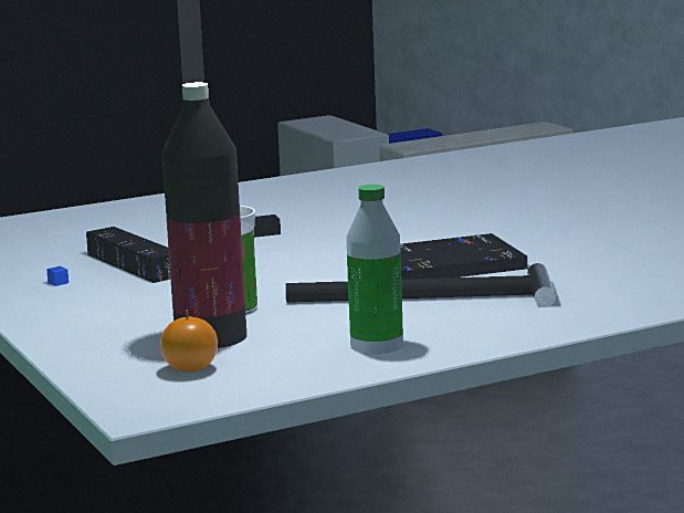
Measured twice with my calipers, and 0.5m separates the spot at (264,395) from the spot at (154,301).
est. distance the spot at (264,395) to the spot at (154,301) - 0.5m
